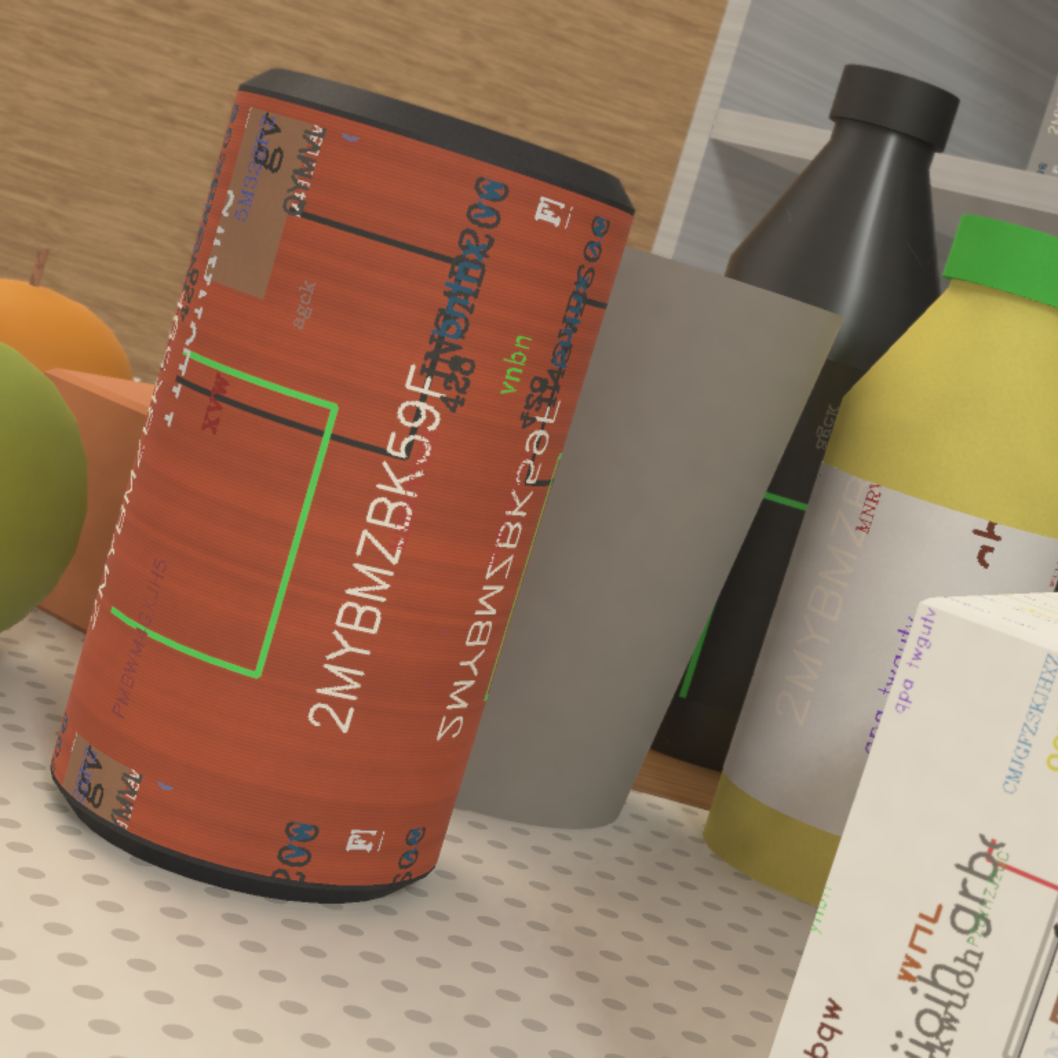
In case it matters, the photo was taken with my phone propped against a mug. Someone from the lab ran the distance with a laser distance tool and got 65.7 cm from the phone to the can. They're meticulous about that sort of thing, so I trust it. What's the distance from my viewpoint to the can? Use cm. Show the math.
Distance from the camera: about 65.7 cm (your figure)
Answer: 65.7 cm
